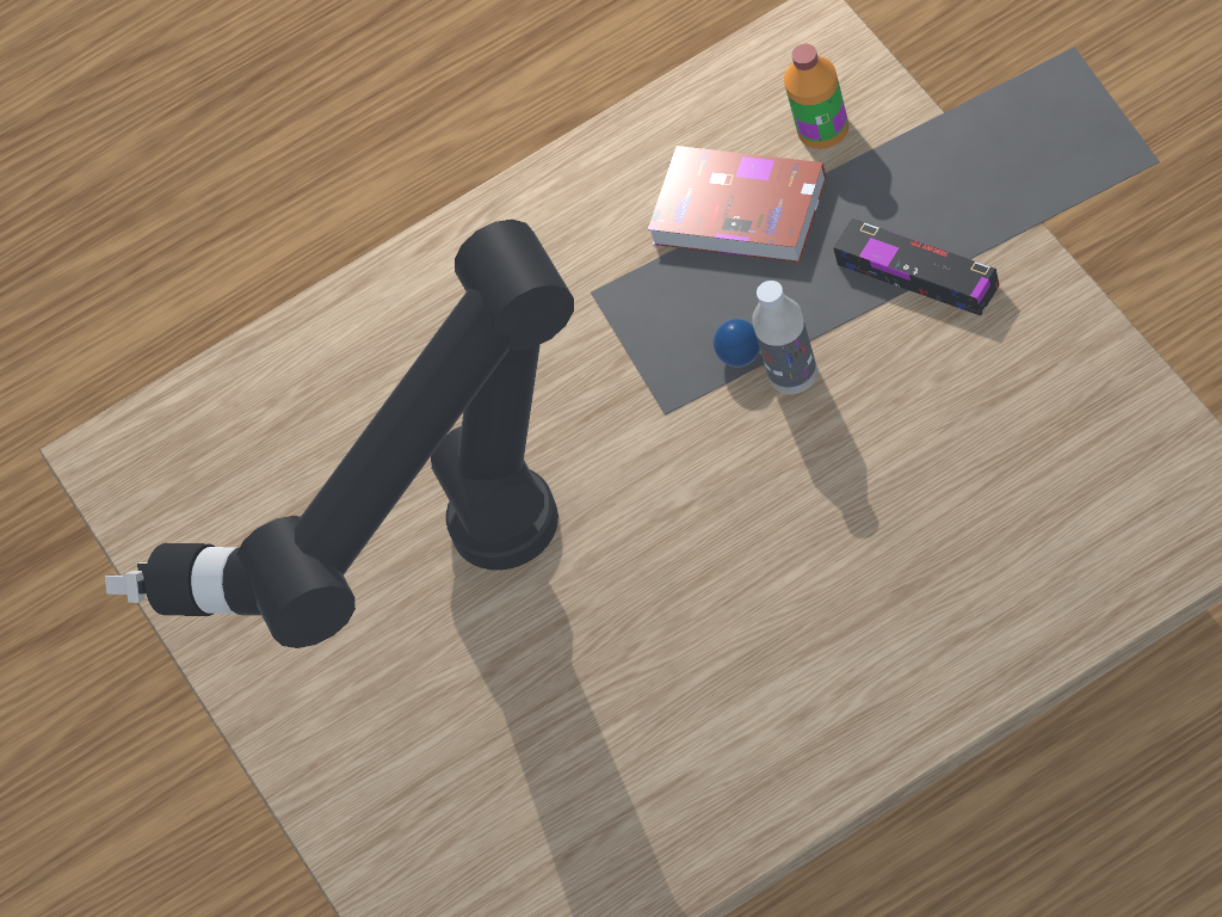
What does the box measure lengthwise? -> Approximately 0.7 ft
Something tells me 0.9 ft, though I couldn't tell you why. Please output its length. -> Approximately 0.7 ft
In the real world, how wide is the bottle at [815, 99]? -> Approximately 0.2 ft
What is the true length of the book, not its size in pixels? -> Approximately 0.6 ft
